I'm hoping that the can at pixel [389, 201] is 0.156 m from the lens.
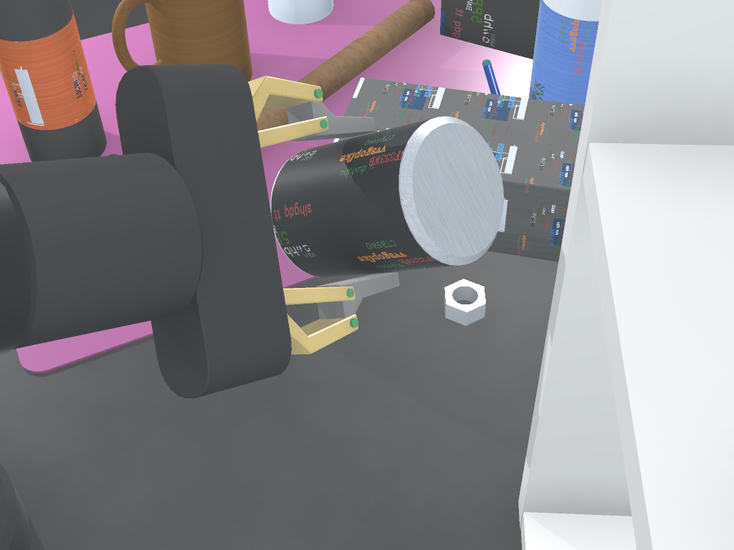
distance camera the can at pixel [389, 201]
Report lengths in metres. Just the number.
0.471

